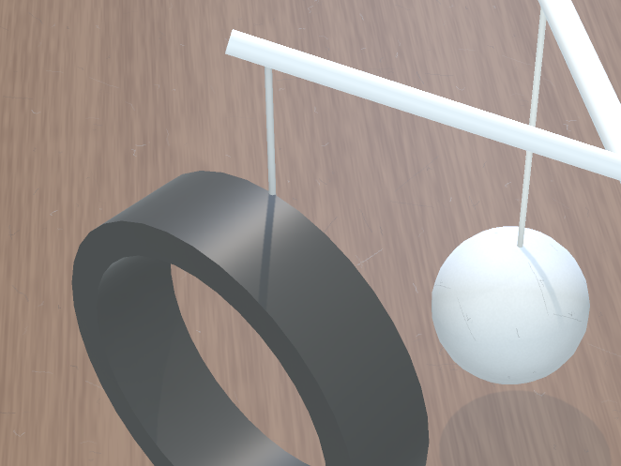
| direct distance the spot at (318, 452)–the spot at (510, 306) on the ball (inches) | 4.2 |
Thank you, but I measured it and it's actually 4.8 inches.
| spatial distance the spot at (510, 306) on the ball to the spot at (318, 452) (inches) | 4.8 |
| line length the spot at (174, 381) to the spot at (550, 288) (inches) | 8.4 |
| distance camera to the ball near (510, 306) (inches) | 25.3 |
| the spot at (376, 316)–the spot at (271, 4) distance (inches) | 23.1 |
